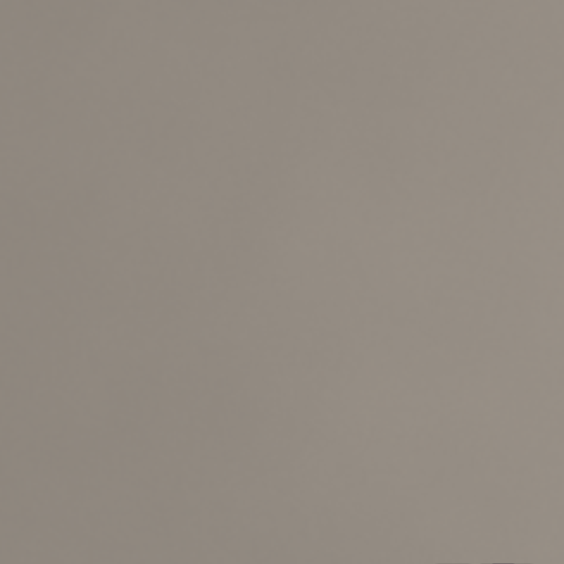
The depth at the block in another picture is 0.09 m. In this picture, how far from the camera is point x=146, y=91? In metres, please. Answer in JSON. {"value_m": 0.13}
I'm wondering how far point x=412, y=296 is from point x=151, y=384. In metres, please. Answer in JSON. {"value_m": 0.03}
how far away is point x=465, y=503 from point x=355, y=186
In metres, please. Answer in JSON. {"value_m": 0.04}
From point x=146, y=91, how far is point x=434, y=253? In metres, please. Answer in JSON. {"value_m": 0.04}
